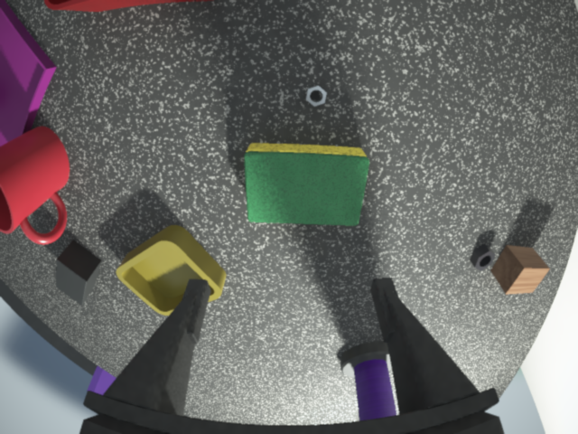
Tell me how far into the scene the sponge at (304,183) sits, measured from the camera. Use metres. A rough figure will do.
0.19
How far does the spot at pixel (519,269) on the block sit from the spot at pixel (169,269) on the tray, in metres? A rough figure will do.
0.39
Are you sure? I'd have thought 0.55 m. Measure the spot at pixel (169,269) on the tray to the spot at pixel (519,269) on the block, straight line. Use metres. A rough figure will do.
0.39
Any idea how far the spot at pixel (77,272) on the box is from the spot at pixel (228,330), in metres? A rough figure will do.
0.21
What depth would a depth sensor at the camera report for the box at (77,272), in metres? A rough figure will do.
0.24
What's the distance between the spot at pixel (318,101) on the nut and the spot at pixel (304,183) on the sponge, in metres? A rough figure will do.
0.06
